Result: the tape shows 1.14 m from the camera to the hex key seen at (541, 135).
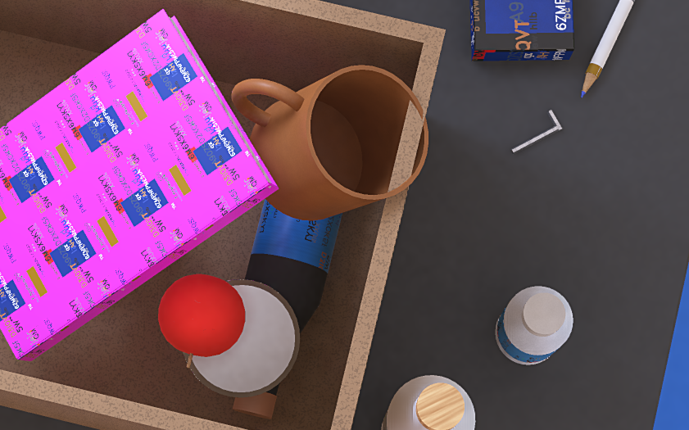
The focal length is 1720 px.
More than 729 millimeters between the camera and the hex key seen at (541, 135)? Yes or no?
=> Yes.
